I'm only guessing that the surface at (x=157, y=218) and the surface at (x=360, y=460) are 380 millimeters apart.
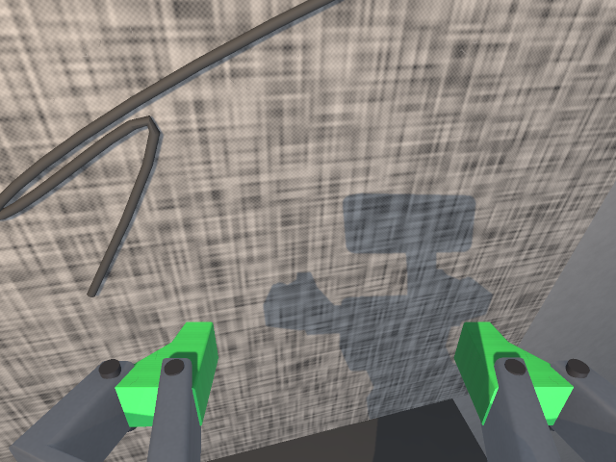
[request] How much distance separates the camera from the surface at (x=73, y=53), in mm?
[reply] Around 171 millimeters.
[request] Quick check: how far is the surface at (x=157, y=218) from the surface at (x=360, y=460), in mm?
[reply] It's about 492 millimeters.
